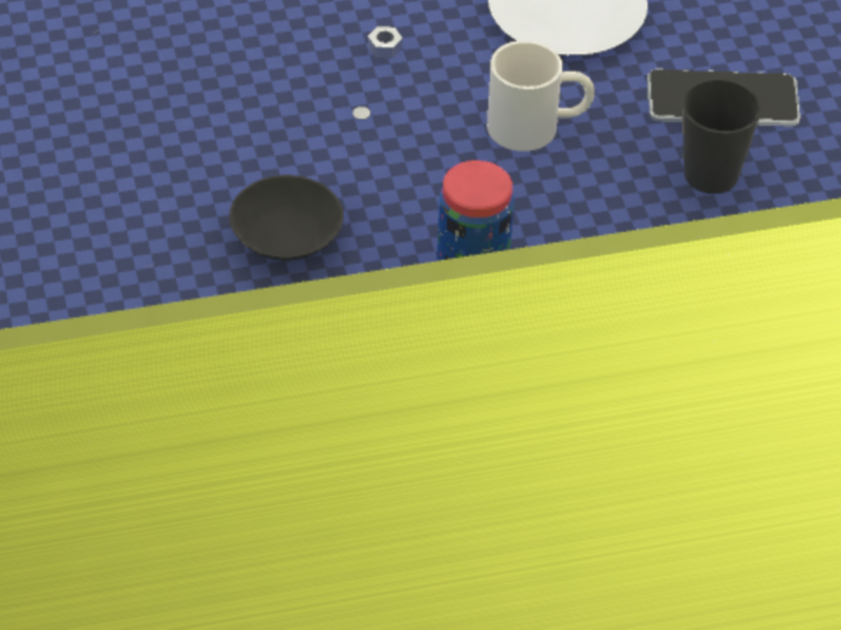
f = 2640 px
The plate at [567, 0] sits 2.96 metres from the camera.
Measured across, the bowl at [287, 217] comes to 0.12 metres.
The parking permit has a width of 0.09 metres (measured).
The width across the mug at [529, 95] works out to 0.11 metres.
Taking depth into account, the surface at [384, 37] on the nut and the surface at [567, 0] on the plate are 0.22 metres apart.
